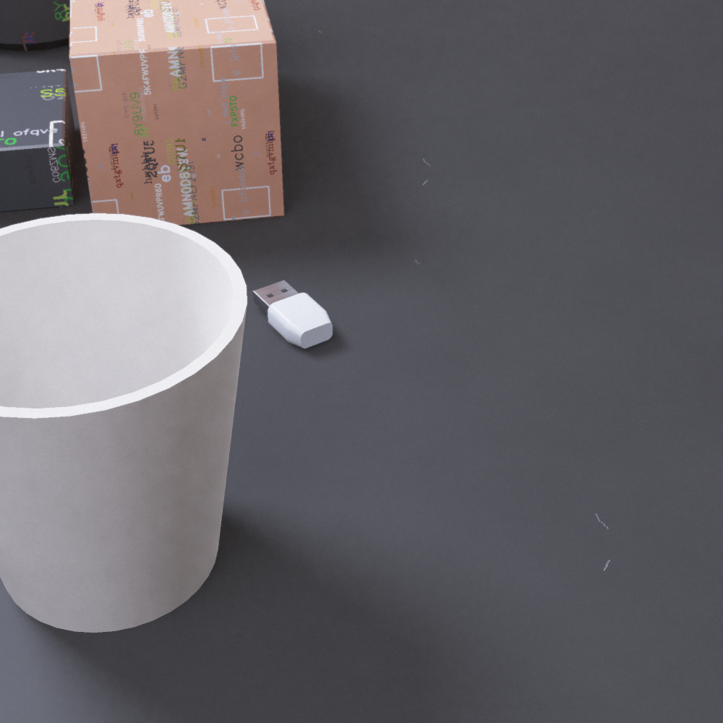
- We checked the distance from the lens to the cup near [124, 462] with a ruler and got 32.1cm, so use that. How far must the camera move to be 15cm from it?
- That comes to 17.1cm.
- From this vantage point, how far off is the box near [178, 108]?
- That's 51.6cm.
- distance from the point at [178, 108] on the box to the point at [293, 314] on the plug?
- I get 10.4cm.
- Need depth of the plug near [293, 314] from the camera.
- That's 47.9cm.
